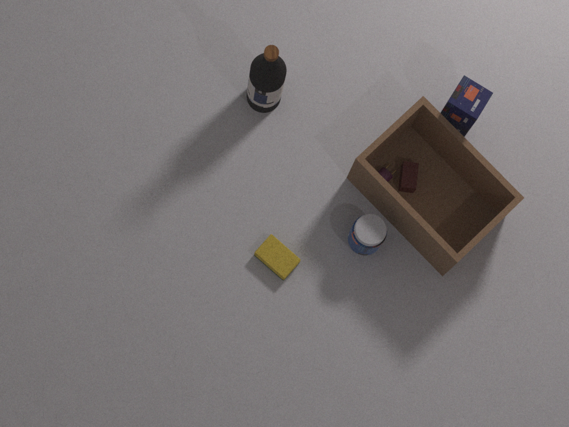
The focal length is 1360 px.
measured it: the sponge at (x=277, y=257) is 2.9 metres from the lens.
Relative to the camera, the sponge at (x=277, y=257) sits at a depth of 2.9 metres.
